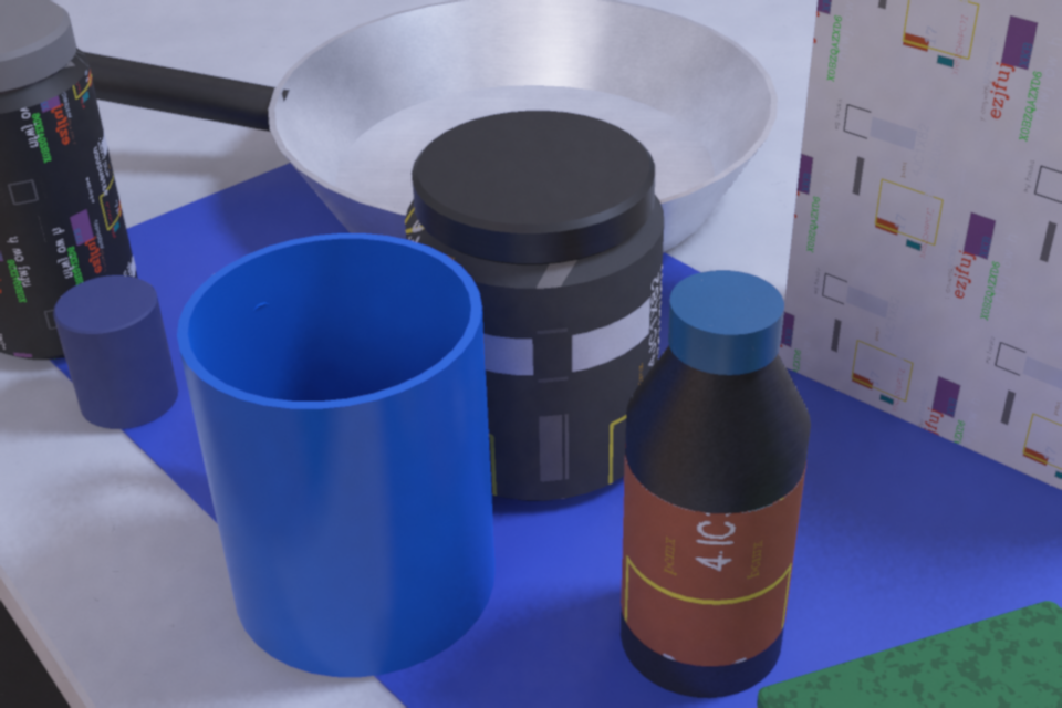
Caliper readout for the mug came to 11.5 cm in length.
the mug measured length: 11.5 cm
